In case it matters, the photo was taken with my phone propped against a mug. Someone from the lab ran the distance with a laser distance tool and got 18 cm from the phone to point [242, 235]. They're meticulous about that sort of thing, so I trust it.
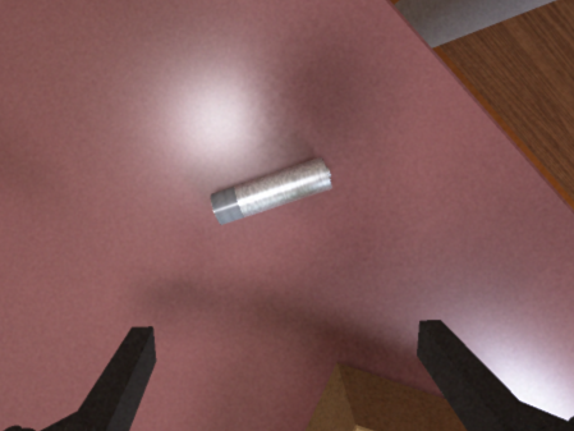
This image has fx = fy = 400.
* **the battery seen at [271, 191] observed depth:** 16.2 cm
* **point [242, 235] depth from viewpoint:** 18 cm
